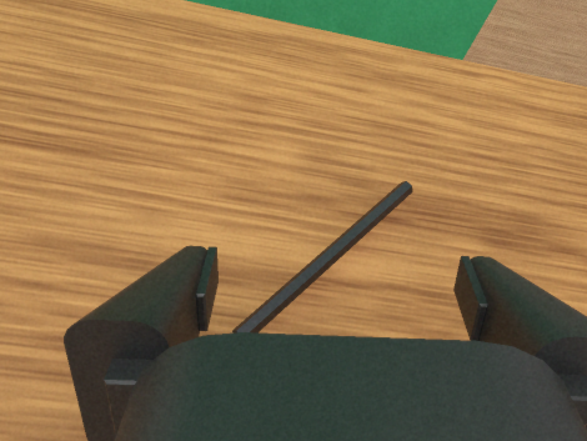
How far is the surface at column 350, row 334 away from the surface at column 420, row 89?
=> around 11.7 cm
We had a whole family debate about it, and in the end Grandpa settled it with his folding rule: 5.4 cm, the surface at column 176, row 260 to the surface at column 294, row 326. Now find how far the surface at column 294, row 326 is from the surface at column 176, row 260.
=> 5.4 cm
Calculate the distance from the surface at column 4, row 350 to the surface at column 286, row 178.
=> around 10.3 cm
